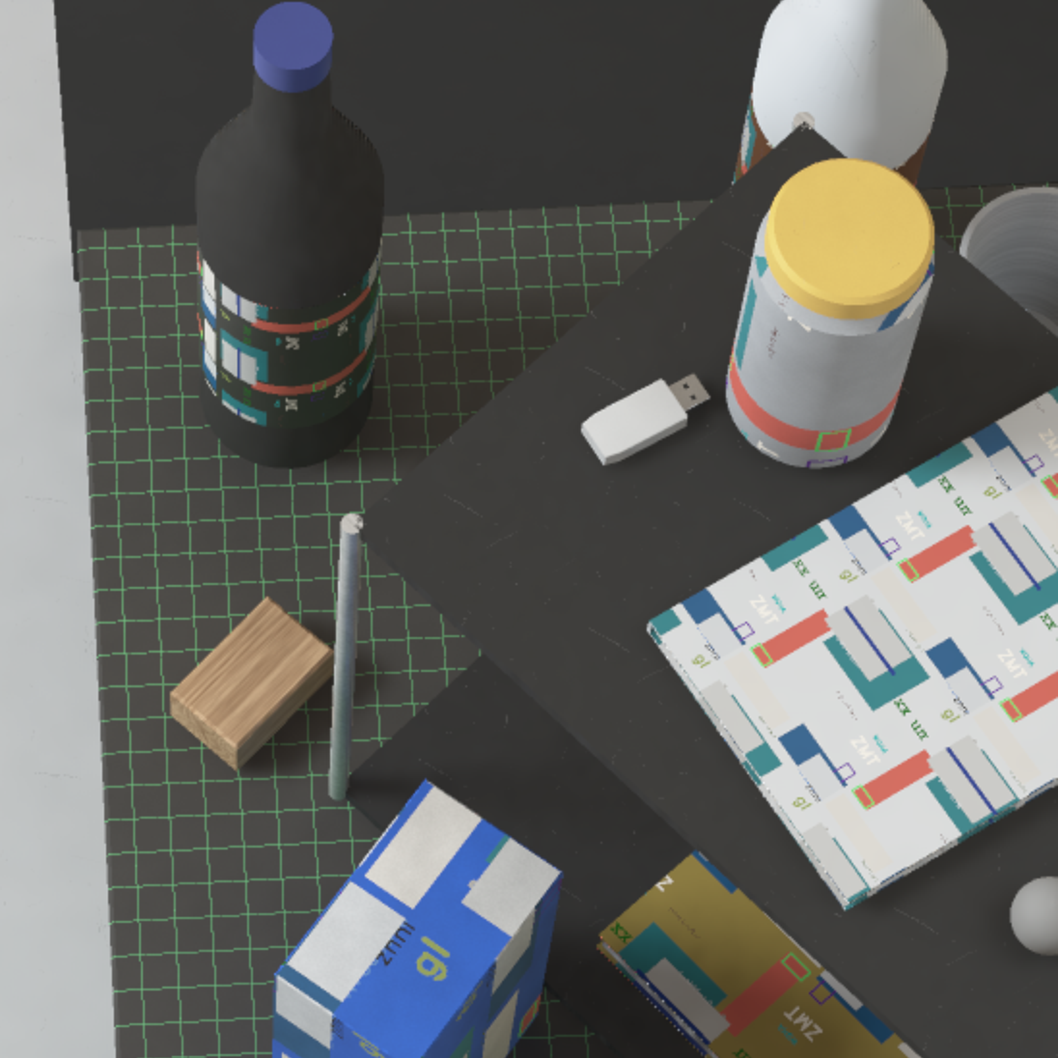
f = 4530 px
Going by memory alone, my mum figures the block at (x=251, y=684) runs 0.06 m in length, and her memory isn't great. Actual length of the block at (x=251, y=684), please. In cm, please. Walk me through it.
Depth ≈ 190.8 cm
Edges: (199, 736), (306, 630)
Span in pixels = √((306 - 199)² + (736 - 630)²) = 151 px
Real span = depth × span in pixels / focal length = 190.8 × 151 / 4530 = 6.4 cm
